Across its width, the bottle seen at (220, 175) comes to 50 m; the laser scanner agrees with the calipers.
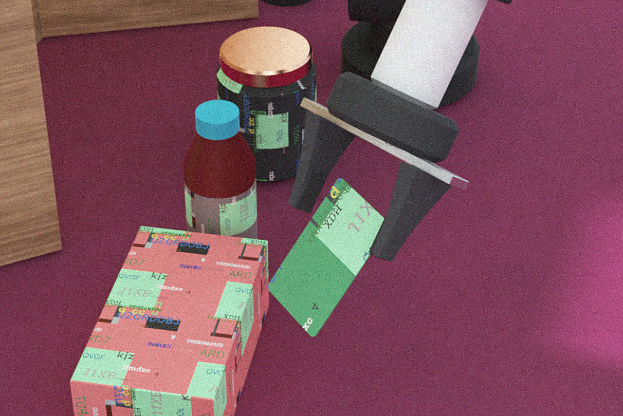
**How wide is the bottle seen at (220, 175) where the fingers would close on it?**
About 50 millimetres, going by the photo. Is 50 m a typo?

